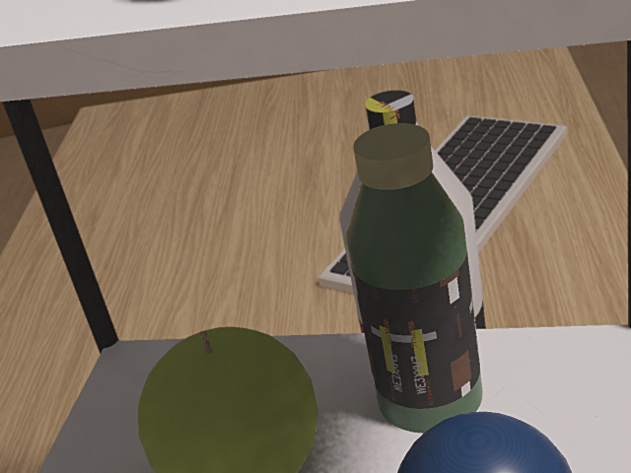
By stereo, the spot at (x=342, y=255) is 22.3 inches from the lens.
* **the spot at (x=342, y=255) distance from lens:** 22.3 inches
